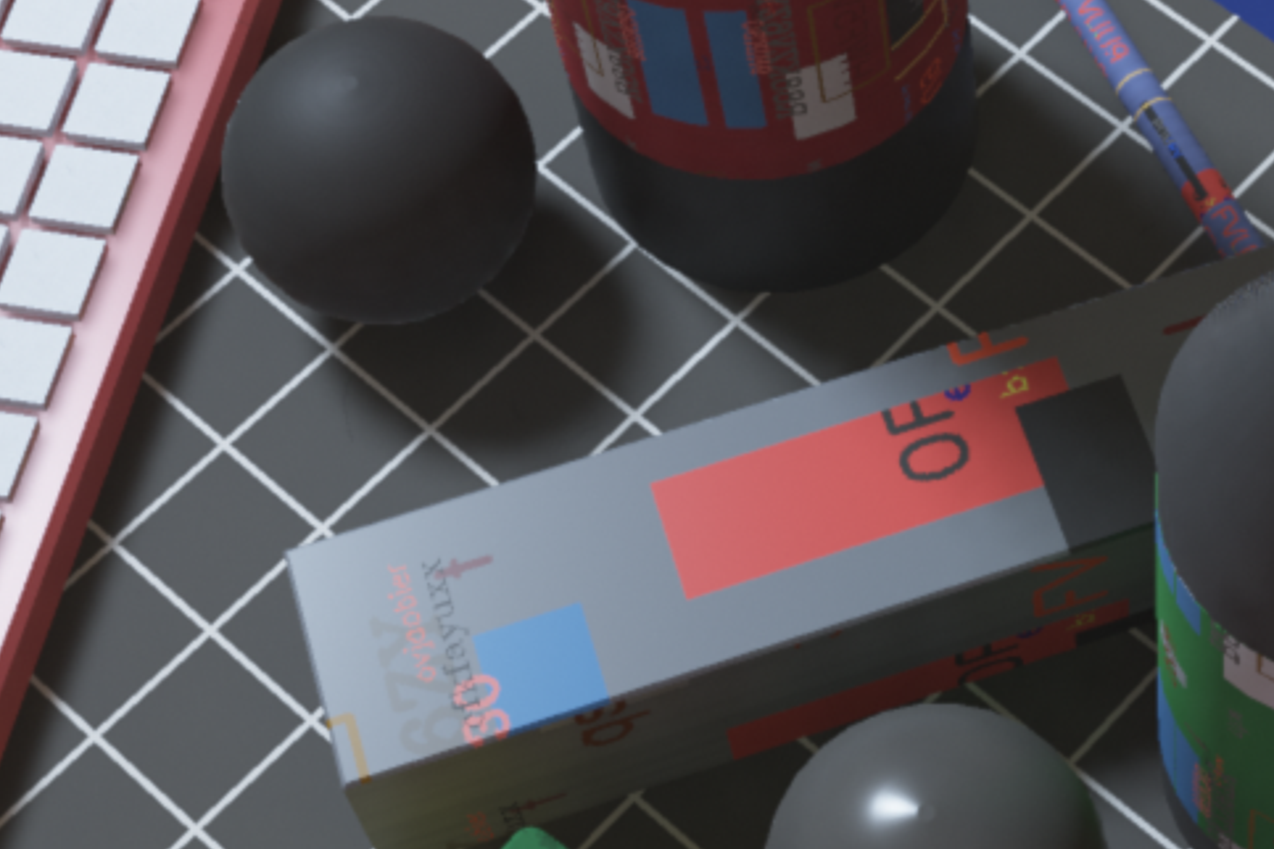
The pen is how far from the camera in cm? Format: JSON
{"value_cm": 66.9}
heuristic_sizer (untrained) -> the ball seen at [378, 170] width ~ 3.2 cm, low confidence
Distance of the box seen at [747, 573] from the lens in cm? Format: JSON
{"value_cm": 57.8}
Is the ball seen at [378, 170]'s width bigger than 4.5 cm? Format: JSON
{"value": true}
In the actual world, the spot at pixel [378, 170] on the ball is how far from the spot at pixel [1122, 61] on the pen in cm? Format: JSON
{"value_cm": 14.7}
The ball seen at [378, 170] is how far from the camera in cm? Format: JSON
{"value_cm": 60.5}
